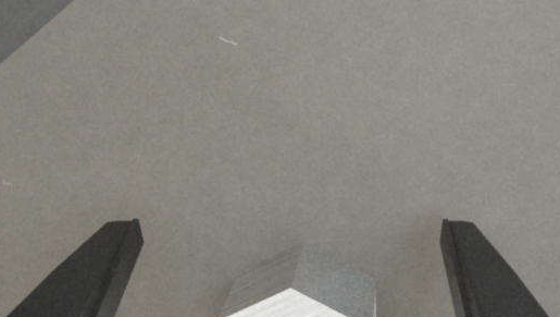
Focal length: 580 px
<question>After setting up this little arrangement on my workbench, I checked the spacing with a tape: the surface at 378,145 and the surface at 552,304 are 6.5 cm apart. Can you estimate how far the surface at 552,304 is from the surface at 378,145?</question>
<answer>6.5 cm</answer>
